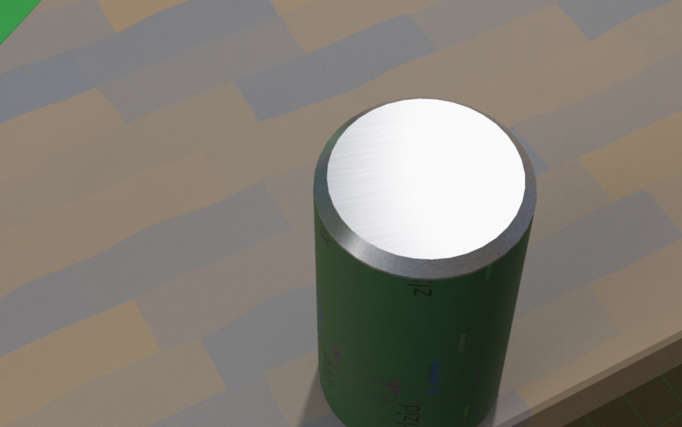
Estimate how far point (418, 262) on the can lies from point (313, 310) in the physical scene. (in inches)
approx. 5.4 inches
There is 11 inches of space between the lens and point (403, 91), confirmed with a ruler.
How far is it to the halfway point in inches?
5.5 inches
